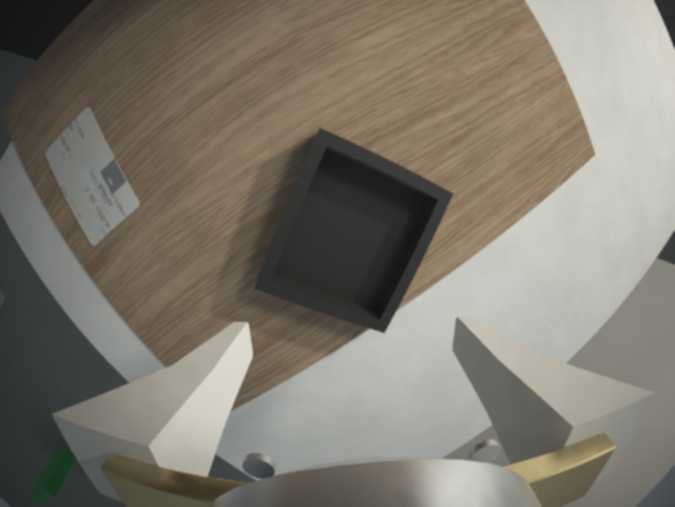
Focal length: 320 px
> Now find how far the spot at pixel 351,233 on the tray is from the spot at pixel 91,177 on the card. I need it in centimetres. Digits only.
18.7
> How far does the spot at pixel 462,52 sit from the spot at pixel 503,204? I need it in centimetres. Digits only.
11.5
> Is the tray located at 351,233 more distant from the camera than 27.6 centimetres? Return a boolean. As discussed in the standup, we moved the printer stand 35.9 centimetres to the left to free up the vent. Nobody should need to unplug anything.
False
